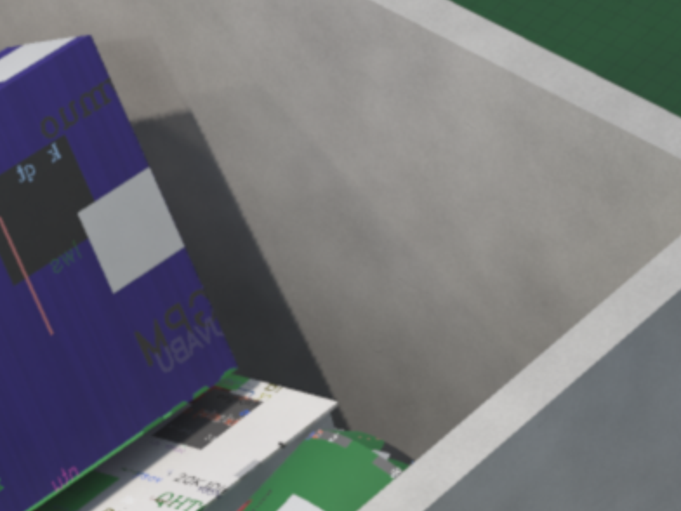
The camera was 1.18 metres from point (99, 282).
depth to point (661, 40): 2.55 metres
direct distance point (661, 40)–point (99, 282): 1.39 metres
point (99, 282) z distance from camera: 1.18 metres
